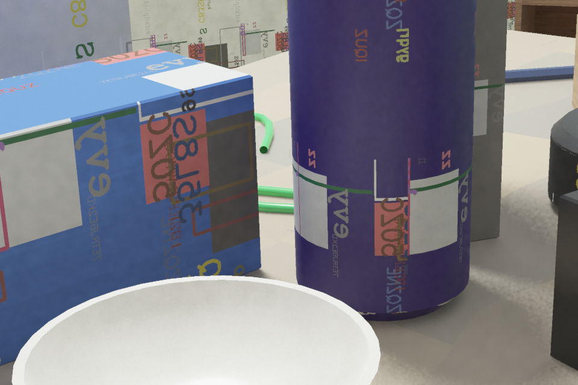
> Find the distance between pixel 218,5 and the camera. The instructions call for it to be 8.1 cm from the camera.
351 cm
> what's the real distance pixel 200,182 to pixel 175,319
6.4 cm
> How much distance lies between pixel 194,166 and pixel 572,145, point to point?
15.4 cm
